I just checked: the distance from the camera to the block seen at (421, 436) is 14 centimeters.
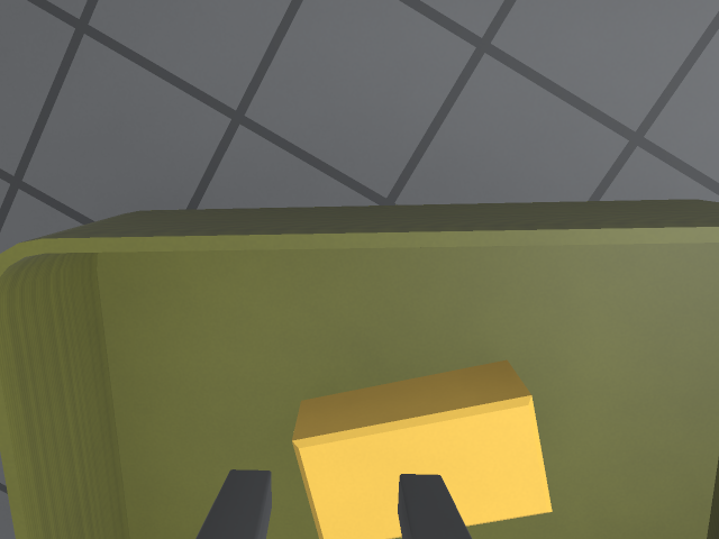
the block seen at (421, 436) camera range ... 14 centimeters
